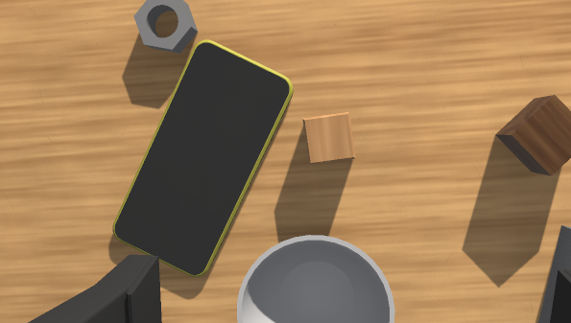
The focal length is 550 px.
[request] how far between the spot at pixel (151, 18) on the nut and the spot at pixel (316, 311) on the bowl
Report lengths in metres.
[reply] The distance is about 0.217 m.
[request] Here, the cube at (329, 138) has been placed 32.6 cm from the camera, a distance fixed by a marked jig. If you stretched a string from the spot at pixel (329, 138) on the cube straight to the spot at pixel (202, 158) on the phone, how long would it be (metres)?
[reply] It comes to 0.085 m.
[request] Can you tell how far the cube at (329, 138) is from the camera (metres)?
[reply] You said it's 0.326 m.
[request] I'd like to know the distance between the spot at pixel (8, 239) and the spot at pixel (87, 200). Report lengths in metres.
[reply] 0.063 m
